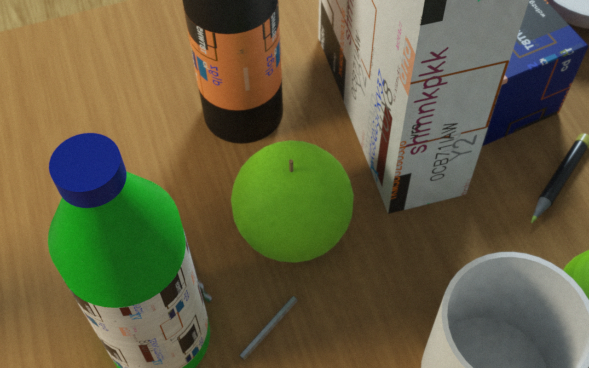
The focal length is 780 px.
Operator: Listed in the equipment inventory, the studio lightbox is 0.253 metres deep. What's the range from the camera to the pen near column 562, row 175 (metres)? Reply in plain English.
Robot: The camera is separated from the pen near column 562, row 175 by 0.542 metres.
